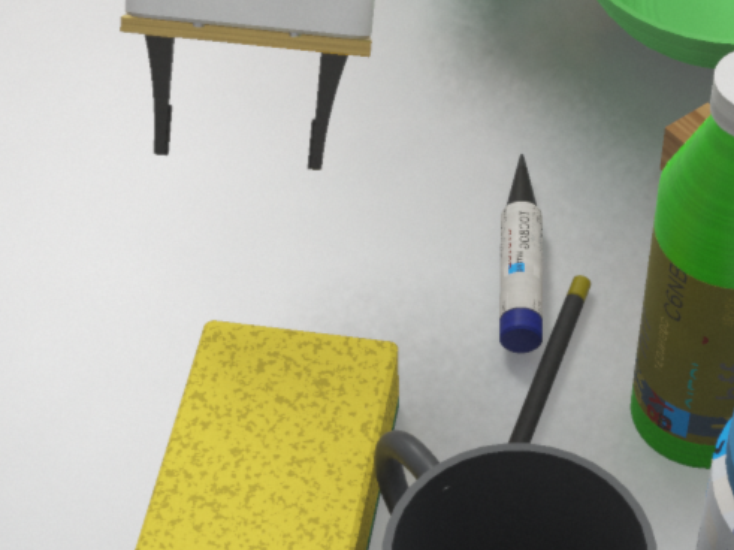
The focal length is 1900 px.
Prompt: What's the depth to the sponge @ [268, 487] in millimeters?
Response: 662

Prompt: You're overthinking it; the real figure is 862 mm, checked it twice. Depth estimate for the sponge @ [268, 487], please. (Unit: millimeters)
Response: 862

